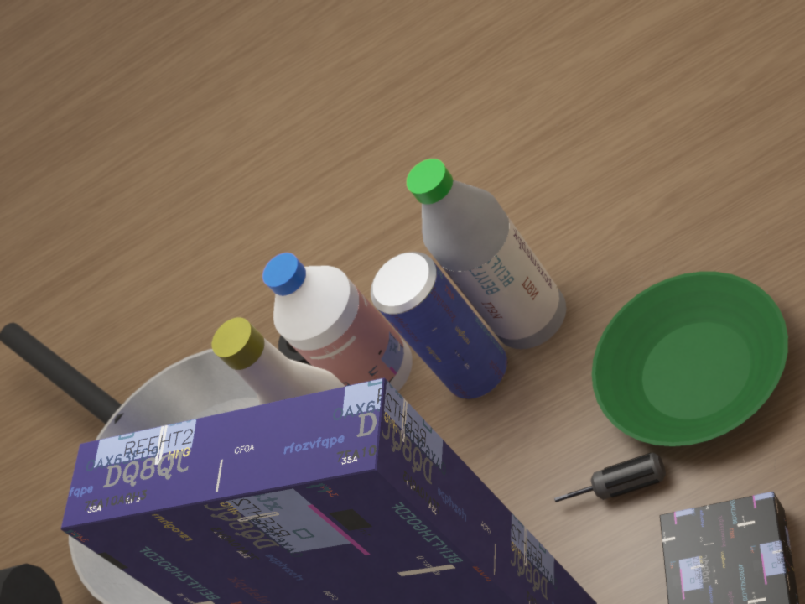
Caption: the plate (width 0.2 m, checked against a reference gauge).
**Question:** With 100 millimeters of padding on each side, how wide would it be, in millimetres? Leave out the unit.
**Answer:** 400

